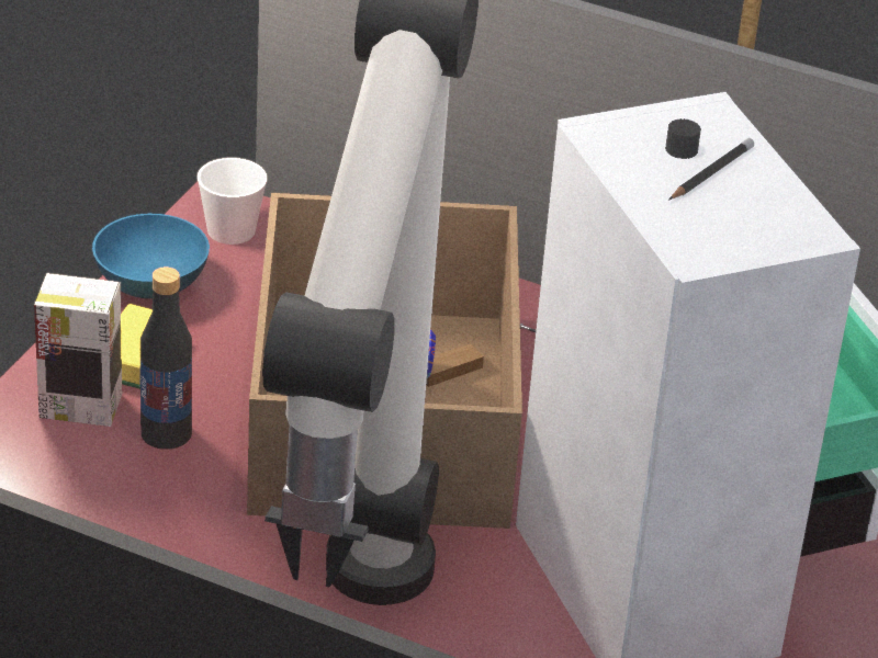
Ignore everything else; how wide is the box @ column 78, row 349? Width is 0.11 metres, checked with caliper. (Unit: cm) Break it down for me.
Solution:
Real span ≈ 11.0 cm (as stated)
No estimate is needed, so the answer is 11.0 cm.
